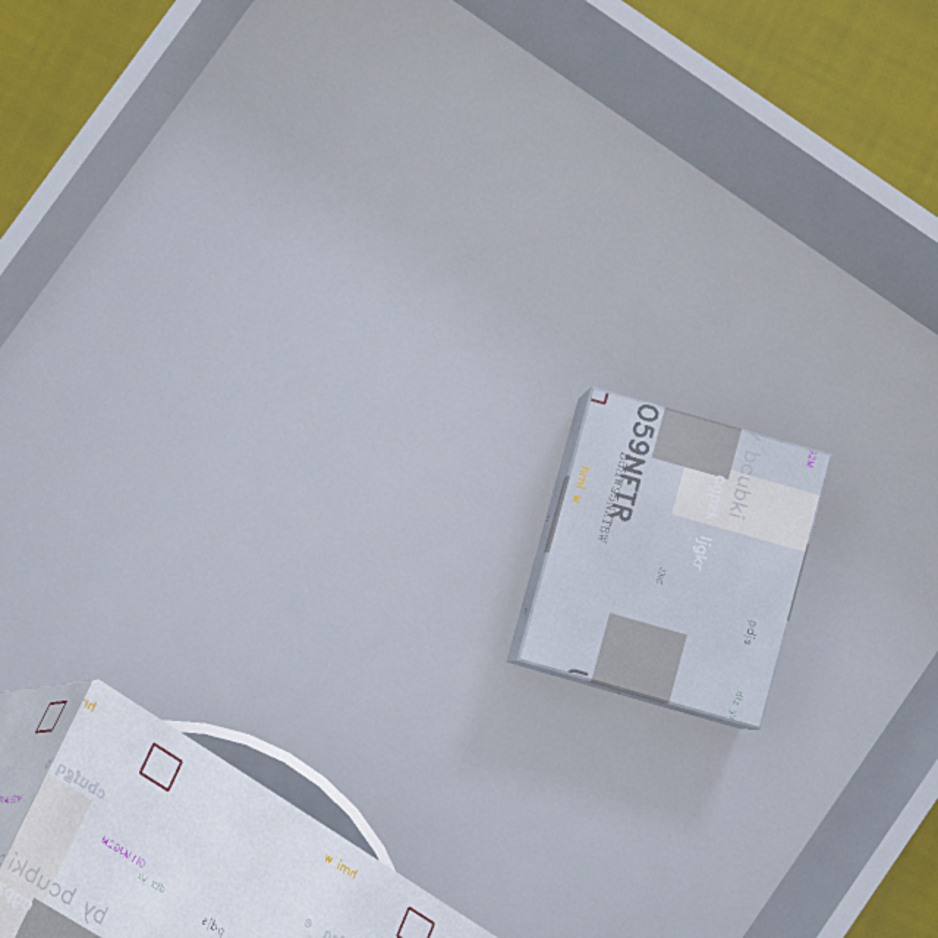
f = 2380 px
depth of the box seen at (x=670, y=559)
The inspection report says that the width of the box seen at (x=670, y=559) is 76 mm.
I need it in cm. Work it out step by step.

Real size = 7.6 cm, as given
Edges: (543, 524), (795, 593)
Size in pixels = √((795 − 543)² + (593 − 524)²) = 261 px
Depth = focal length × real size / size in pixels = 2380 × 7.6 / 261 = 69.3 cm
